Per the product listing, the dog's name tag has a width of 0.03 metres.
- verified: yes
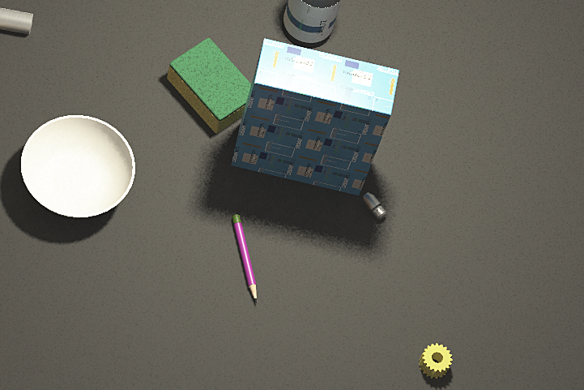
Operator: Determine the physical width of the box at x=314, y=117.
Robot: 0.17 metres
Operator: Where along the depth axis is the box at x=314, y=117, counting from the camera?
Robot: 2.68 metres
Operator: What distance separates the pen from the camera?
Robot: 2.75 metres
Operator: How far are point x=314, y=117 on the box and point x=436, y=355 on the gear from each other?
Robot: 0.32 metres
